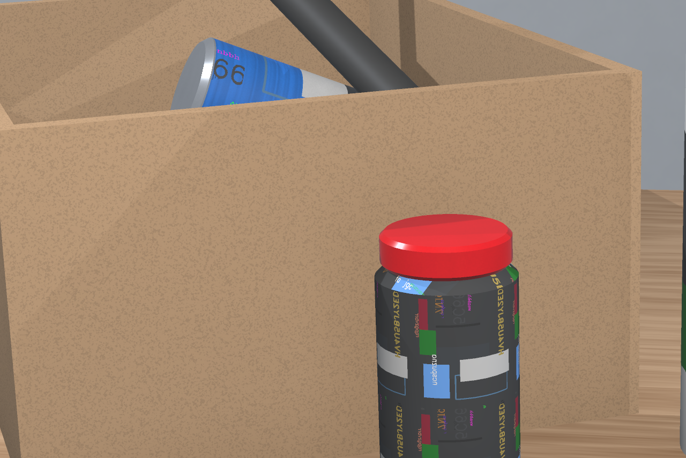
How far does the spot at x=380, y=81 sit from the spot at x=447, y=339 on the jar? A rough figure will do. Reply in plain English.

~0.21 m

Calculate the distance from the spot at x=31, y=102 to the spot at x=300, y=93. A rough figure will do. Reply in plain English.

About 0.2 m apart.

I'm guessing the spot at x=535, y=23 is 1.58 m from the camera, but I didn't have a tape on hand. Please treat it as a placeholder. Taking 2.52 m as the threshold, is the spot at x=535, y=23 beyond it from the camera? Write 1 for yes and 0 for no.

1

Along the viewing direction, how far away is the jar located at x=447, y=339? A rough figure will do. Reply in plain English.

0.76 m from the camera.

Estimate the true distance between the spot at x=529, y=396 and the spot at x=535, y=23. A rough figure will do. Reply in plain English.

Around 2.65 m, point to point.

